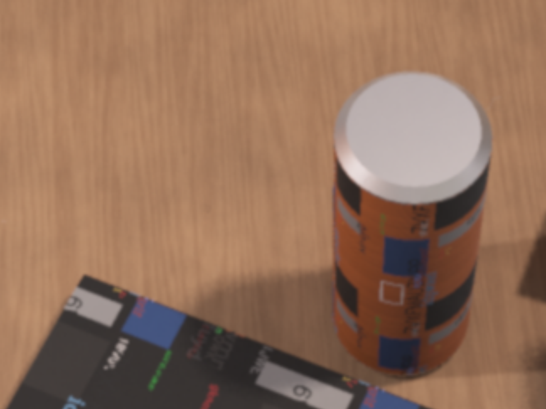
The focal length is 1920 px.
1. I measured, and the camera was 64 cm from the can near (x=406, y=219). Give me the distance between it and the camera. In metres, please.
Seen from the camera, the can near (x=406, y=219) lies at a depth of 0.64 m.
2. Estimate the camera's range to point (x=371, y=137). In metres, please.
The camera sees point (x=371, y=137) at a depth of 0.64 m.
